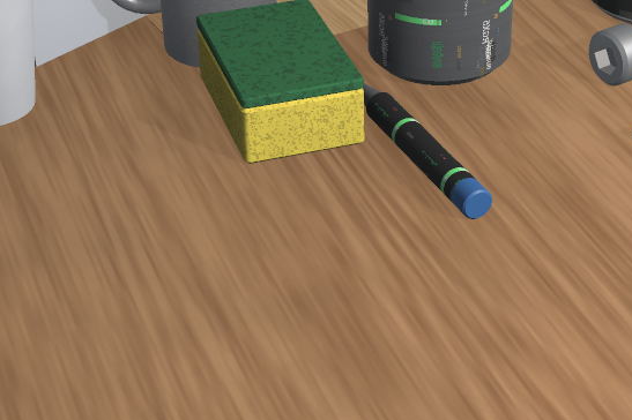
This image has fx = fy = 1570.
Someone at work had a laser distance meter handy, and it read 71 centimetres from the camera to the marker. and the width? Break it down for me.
Distance from the camera: about 71.0 cm (your figure)
Edges: (412, 161), (434, 138)
Size in pixels = sqrt((434 - 412)^2 + (161 - 138)^2) = 32 px
Physical size = distance from the camera * size in pixels / focal length = 71.0 * 32 / 1570 = 1.4 cm
